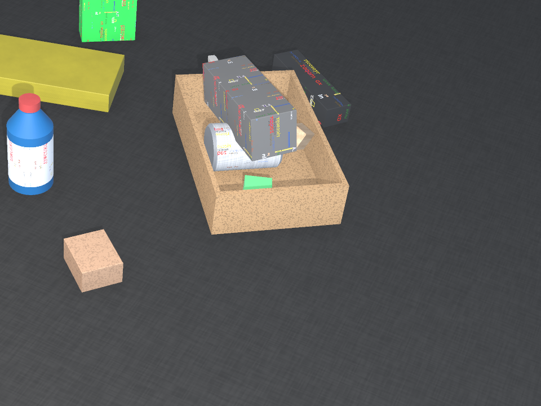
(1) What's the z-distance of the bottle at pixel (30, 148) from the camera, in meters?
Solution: 1.53 m
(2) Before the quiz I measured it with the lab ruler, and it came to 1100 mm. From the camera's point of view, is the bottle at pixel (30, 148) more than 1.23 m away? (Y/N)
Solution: N
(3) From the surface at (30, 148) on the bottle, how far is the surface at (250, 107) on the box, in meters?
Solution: 0.23 m
